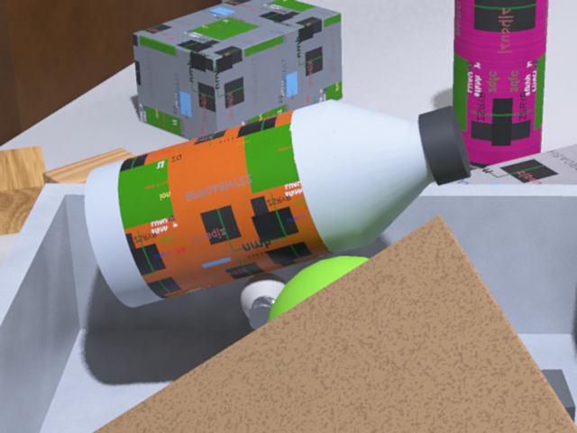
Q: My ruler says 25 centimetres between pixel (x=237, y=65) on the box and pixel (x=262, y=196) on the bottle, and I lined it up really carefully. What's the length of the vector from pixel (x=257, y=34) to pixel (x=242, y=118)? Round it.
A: Between pixel (x=257, y=34) and pixel (x=242, y=118), the distance is 4 centimetres.
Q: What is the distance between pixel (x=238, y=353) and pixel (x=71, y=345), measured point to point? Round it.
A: Measured point to point, pixel (x=238, y=353) and pixel (x=71, y=345) are 21 centimetres apart.
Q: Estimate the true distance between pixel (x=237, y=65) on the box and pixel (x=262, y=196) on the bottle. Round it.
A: Going straight from pixel (x=237, y=65) on the box to pixel (x=262, y=196) on the bottle covers 25 centimetres.
